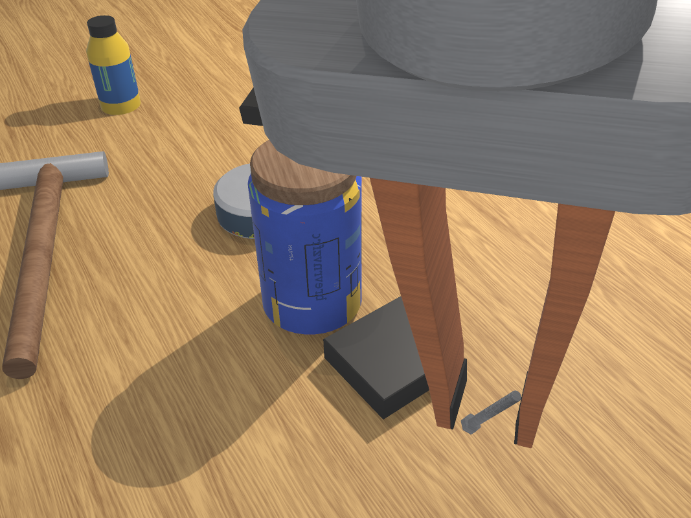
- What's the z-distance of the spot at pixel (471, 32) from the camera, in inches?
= 5.2
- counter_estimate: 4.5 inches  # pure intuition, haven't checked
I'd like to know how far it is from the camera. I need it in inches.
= 5.2
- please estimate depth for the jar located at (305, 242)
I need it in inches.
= 22
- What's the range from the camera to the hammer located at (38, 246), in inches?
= 27
